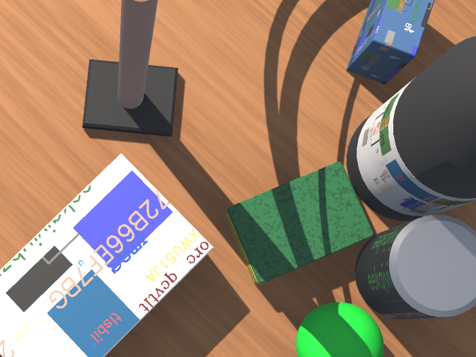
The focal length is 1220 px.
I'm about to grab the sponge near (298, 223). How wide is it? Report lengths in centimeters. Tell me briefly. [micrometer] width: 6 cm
6 cm, going by the figure you gave.
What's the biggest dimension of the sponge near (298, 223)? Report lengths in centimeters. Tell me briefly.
10 cm end to end.
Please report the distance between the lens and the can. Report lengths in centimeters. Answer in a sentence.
It's 80 cm away.
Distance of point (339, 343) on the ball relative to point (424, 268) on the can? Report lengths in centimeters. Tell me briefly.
Straight line: 9 cm.
